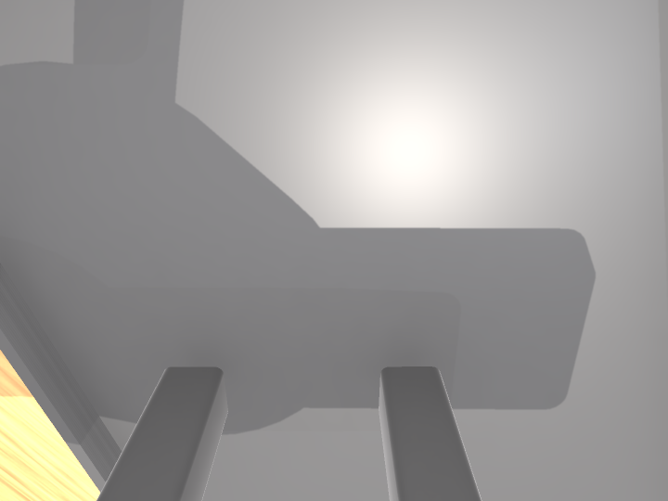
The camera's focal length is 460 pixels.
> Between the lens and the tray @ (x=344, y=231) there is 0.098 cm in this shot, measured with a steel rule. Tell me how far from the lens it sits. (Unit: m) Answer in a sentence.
About 0.098 m, going by the photo. Is 0.098 cm a typo?
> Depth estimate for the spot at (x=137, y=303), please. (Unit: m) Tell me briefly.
0.106 m or so.
